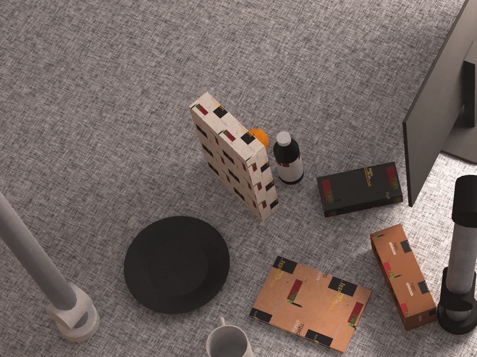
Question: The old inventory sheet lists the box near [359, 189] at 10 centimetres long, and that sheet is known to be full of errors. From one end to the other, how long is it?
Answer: 17 centimetres.

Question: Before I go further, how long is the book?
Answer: 22 centimetres.

